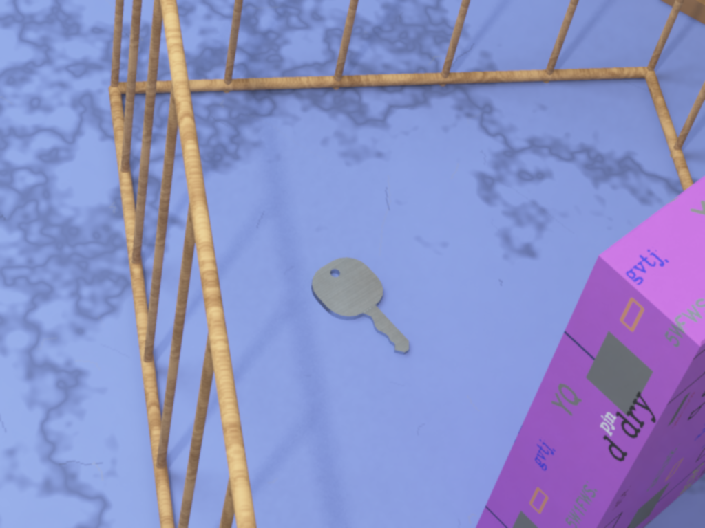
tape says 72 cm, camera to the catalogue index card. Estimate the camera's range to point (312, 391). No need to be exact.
68 cm
